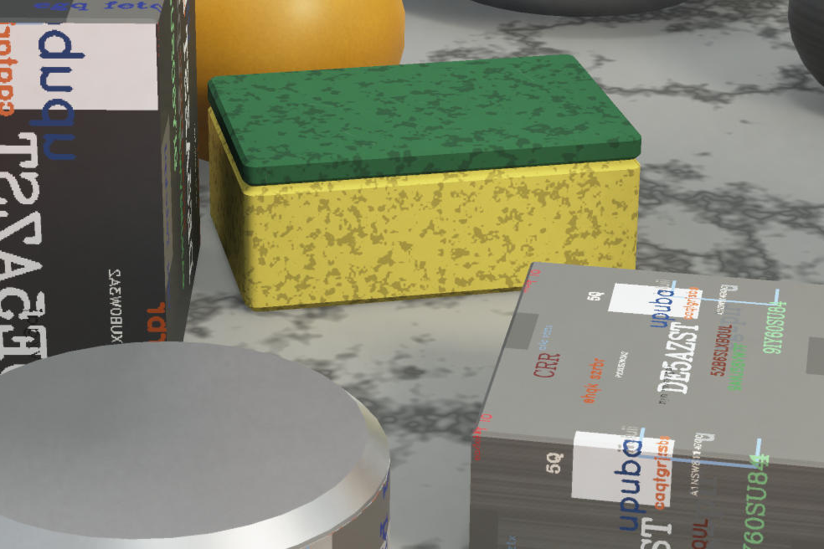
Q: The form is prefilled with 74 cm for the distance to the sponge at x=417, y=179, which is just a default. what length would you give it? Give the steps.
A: Depth: about 61.7 cm
Edge pixels: (210, 195), (638, 168)
Span in pixels = sqrt((638 - 210)^2 + (195 - 168)^2) = 429 px
Focal length: about 2600 px
Actual span = depth * span in pixels / focal length = 61.7 * 429 / 2600 = 10.2 cm
